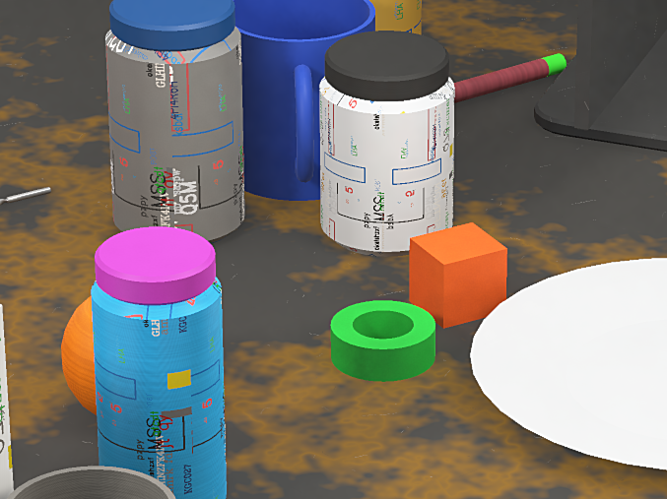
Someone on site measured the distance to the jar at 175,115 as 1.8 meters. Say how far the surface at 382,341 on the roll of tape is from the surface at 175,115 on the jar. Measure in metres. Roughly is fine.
0.2

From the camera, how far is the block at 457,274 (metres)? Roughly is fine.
1.8

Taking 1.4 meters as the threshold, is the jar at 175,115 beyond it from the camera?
yes

